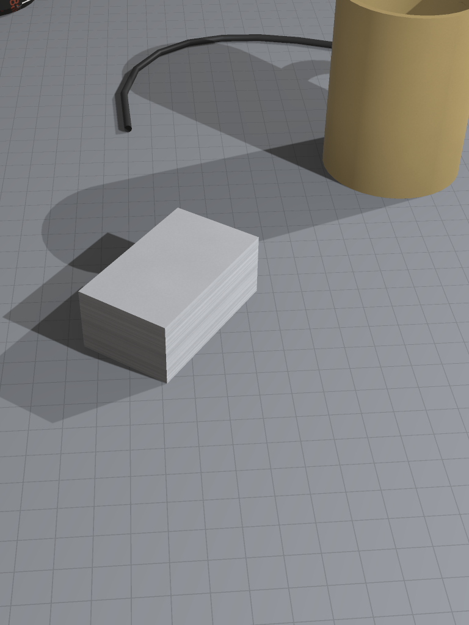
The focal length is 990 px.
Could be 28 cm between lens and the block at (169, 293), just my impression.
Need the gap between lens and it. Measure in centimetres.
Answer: 36.8 cm
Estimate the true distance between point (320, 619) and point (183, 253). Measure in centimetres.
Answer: 15.4 cm
